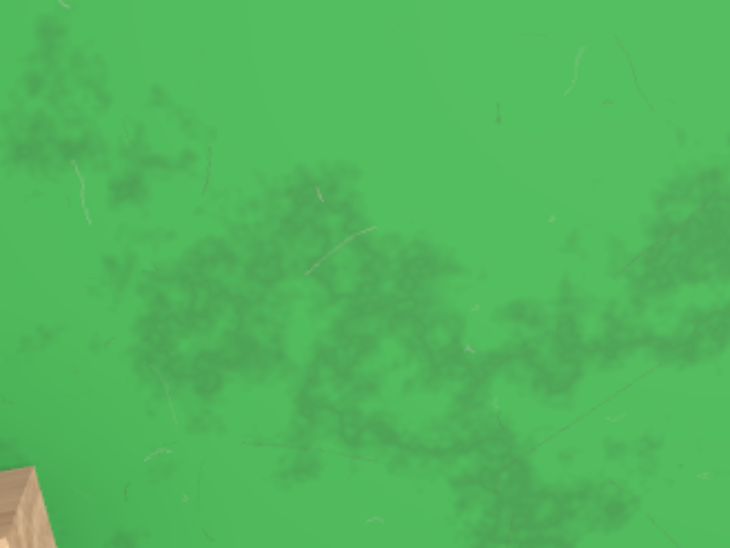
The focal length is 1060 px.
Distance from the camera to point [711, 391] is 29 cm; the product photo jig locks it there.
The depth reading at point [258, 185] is 26 cm.
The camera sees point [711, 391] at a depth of 29 cm.
